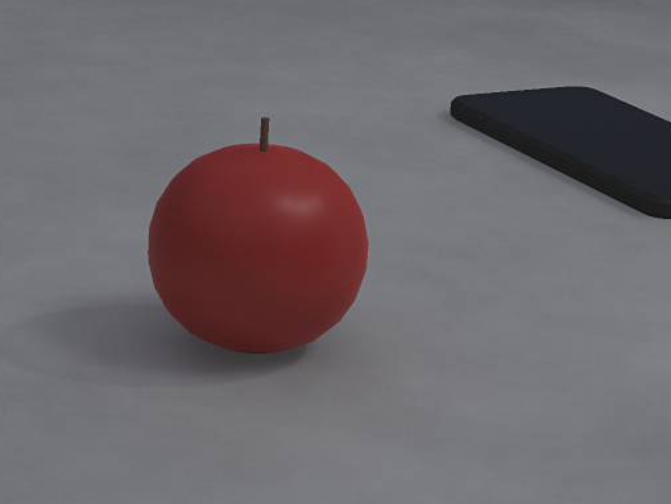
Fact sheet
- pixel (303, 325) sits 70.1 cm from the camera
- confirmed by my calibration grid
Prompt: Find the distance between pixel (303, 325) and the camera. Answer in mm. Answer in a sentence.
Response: The distance between the lens and pixel (303, 325) is 701 millimetres.

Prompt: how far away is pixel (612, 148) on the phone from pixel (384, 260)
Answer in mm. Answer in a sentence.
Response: From pixel (612, 148) on the phone to pixel (384, 260) it is 163 millimetres.

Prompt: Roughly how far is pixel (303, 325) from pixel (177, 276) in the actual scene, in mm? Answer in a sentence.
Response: From pixel (303, 325) to pixel (177, 276) it is 41 millimetres.

